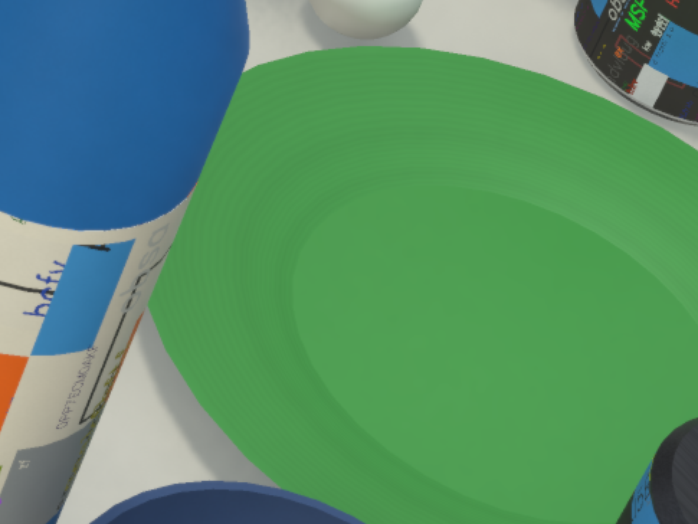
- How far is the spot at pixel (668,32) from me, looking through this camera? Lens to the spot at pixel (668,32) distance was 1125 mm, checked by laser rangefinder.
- 1125 mm
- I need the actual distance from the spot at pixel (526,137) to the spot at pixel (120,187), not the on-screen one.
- Around 344 mm
